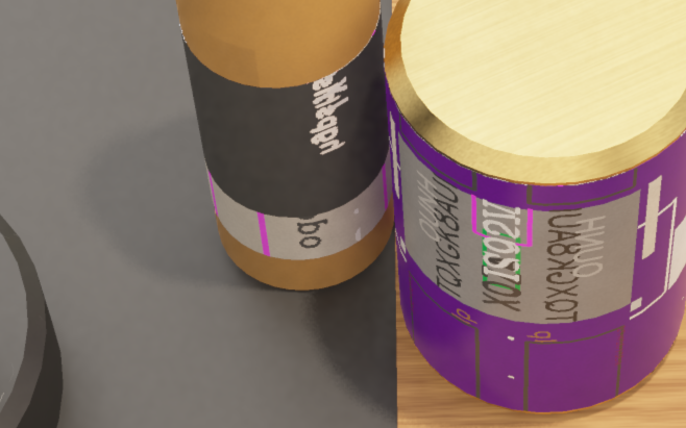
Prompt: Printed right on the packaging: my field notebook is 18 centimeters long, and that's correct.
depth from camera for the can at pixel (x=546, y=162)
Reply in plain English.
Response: 48.7 centimeters from the camera.

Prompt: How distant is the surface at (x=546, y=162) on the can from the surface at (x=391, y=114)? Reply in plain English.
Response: They're about 4.3 centimeters apart.

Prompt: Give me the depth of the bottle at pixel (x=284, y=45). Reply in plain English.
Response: About 51.5 centimeters.

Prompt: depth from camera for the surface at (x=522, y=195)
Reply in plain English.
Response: The camera is 49.3 centimeters from the surface at (x=522, y=195).

